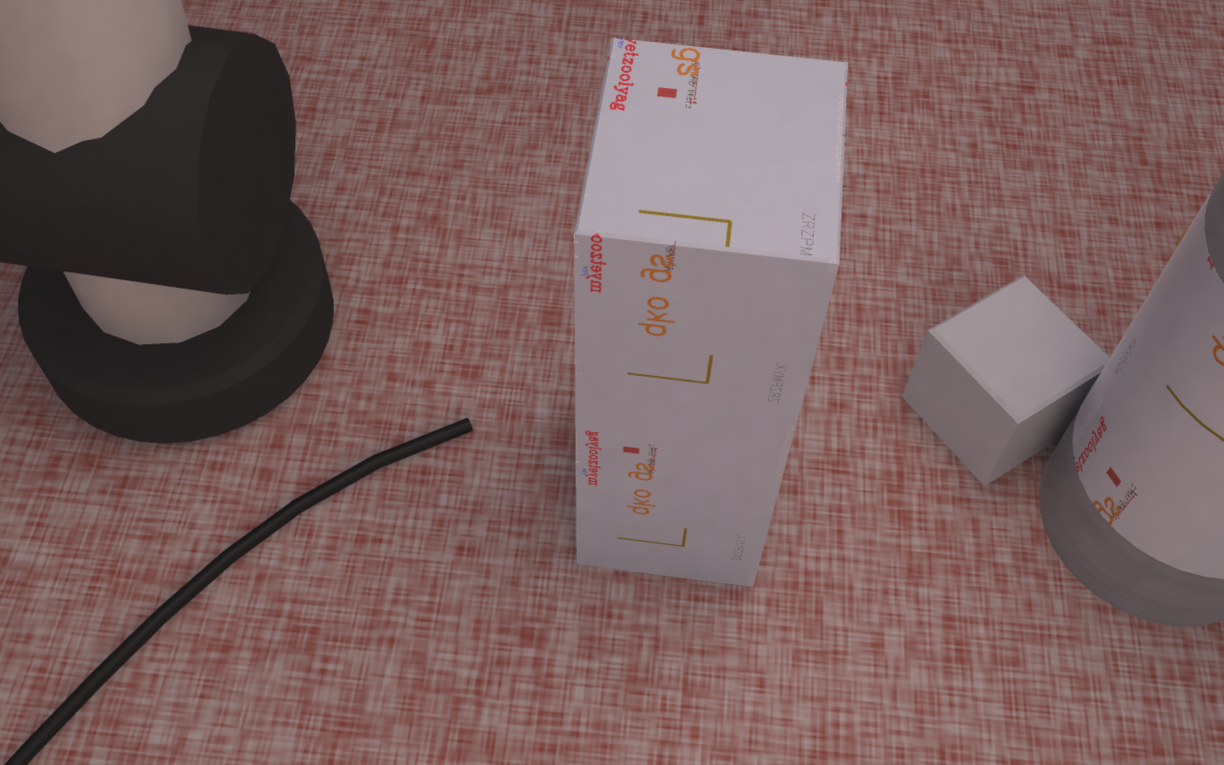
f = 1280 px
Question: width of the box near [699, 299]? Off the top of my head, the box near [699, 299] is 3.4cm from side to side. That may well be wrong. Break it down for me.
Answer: Distance ≈ 33.2 cm
Opposite edges: (574, 300), (821, 327)
Size in pixels = √((821 - 574)² + (327 - 300)²) = 248 px
Real size = distance × size in pixels / focal length = 33.2 × 248 / 1280 = 6.4 cm
